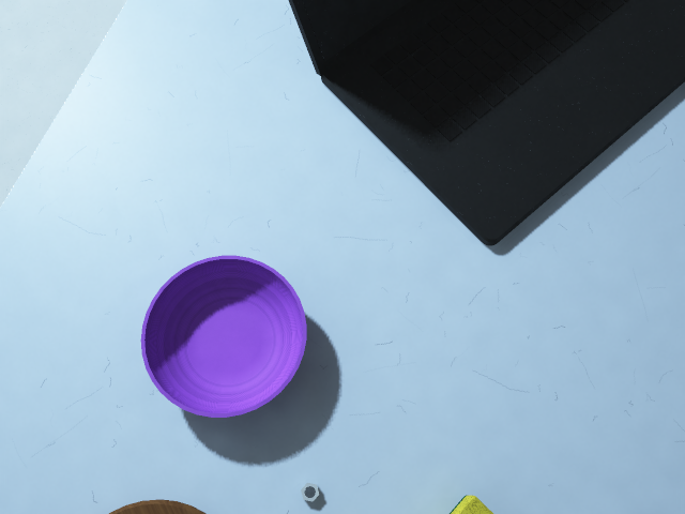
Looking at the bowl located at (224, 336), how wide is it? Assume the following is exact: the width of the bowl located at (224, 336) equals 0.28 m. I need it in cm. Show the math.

Physical size ≈ 28.0 cm (as stated)
No estimate is needed, so the answer is 28.0 cm.
